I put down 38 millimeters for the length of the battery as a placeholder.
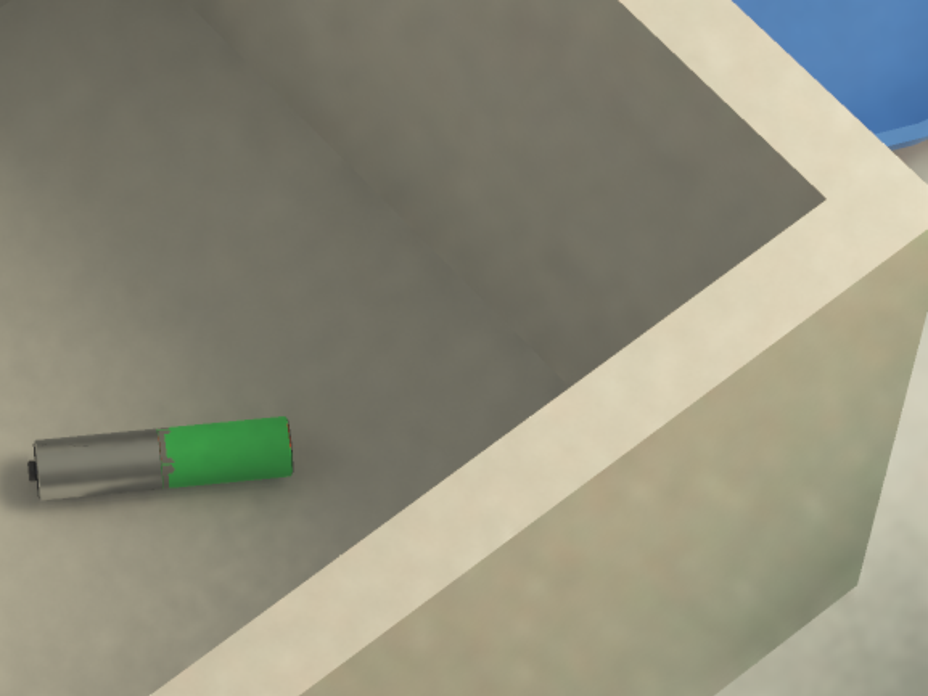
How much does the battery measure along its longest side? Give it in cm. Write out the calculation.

Distance ≈ 79.0 cm
Endpoints: (29, 471), (292, 445)
Size in the image = sqrt((292 - 29)^2 + (471 - 445)^2) = 264 px
Focal length ≈ 4620 px
Physical size = distance * size in the image / focal length = 79.0 * 264 / 4620 = 4.5 cm
